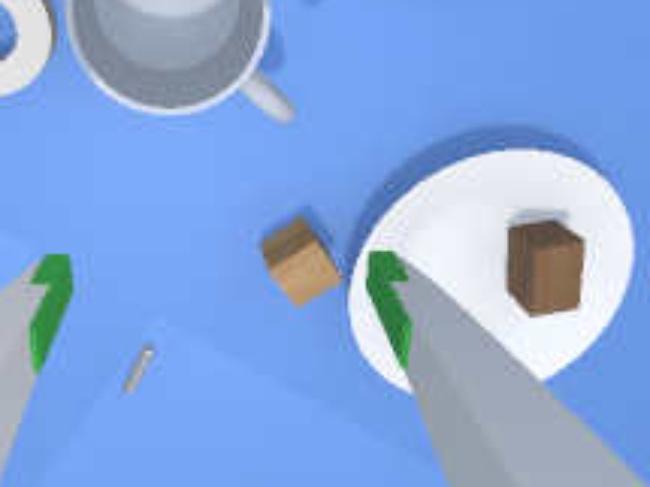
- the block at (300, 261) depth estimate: 34 centimeters
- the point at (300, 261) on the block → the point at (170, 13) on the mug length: 15 centimeters
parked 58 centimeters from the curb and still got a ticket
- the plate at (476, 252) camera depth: 40 centimeters
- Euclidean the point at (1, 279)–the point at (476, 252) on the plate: 29 centimeters
